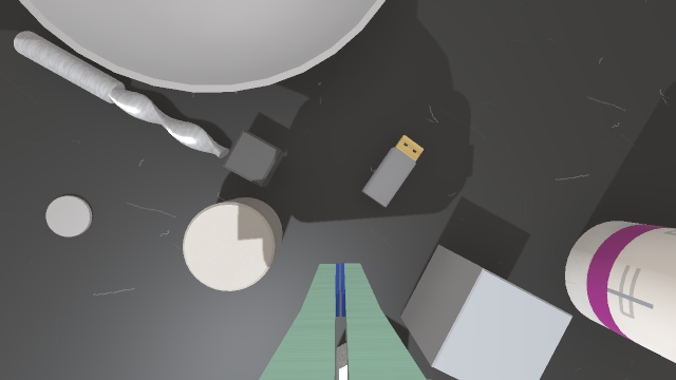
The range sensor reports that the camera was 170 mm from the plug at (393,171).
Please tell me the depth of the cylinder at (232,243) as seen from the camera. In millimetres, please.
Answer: 138 mm
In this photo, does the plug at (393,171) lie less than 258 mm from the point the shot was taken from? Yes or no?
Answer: yes
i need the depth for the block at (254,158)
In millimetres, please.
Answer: 151 mm
